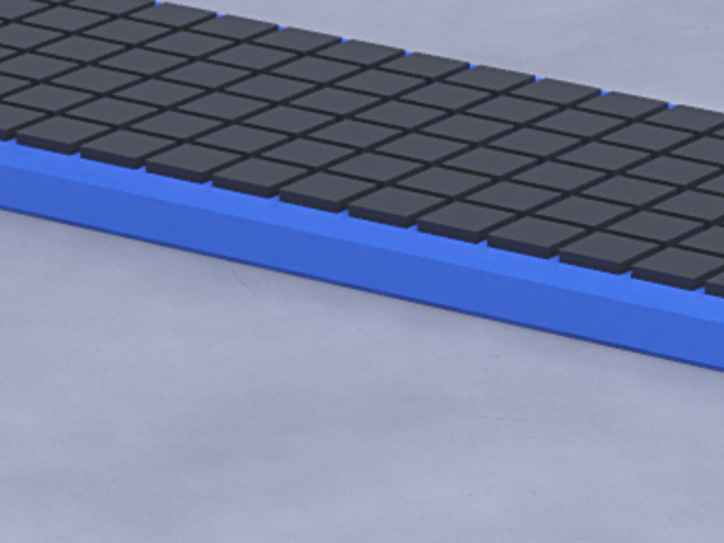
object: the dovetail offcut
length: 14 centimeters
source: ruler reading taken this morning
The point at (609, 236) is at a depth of 145 centimeters.
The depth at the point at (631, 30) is 167 centimeters.
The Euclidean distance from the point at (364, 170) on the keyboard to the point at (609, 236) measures 7 centimeters.
